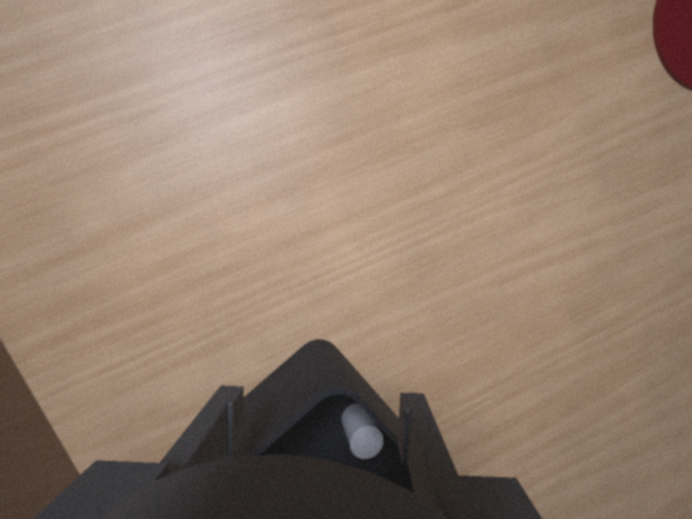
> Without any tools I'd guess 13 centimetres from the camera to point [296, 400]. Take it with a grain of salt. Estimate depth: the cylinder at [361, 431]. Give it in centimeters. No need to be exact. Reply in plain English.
Around 22 centimetres.
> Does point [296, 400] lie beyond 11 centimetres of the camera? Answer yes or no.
yes
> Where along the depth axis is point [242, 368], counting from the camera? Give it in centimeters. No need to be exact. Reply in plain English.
The camera is 24 centimetres from point [242, 368].
